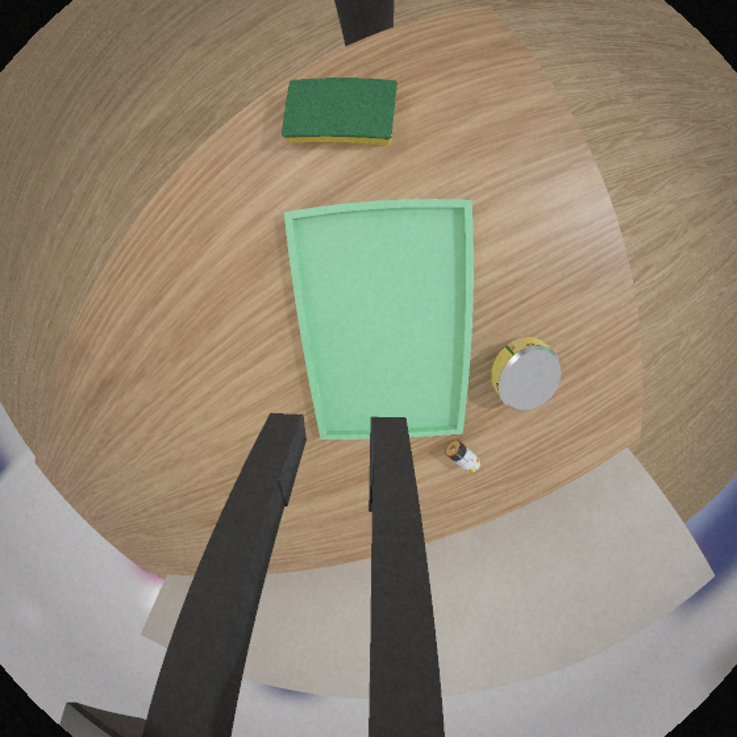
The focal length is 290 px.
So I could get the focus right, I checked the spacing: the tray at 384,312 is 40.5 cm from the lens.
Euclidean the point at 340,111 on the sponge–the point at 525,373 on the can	43.4 cm
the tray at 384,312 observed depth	40.5 cm
